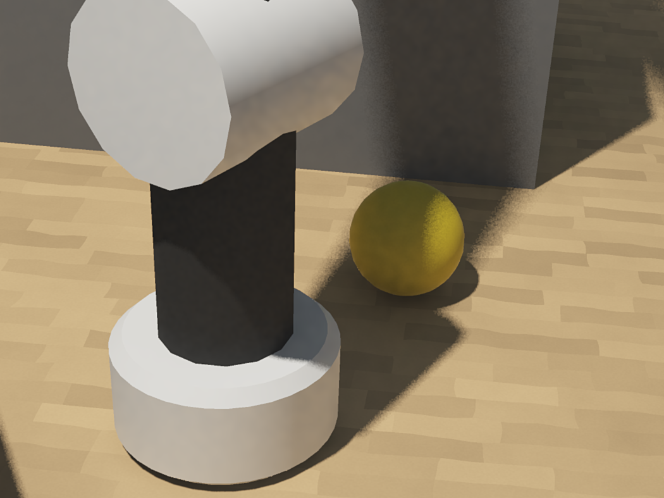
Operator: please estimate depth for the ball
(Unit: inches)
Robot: The camera is 16 in from the ball.
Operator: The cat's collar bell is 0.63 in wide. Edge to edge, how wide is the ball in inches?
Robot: Maybe 1.6 in.
